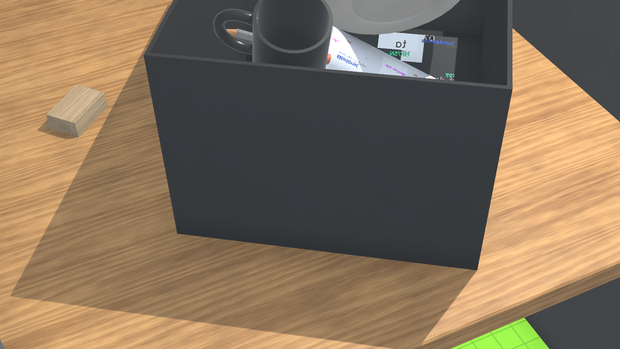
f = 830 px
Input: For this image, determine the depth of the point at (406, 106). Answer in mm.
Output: Approx. 674 millimeters.
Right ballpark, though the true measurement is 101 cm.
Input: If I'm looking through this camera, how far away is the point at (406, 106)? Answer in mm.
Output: 1010 millimeters.
